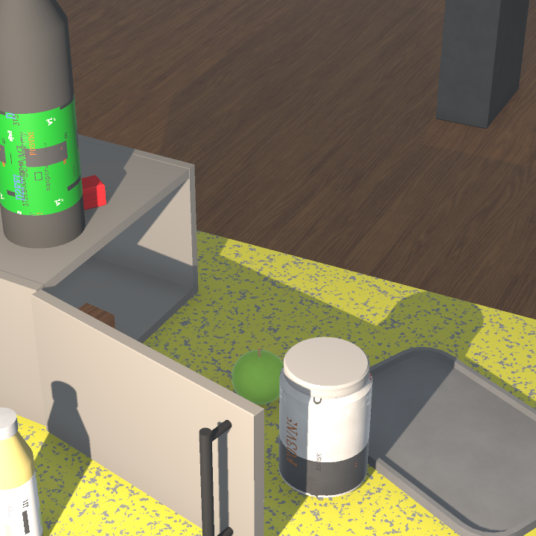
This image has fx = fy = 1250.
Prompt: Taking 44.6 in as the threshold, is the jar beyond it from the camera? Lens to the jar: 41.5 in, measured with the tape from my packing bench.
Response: no

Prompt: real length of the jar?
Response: 5.6 in.

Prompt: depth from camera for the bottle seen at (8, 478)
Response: It's 39.6 in away.

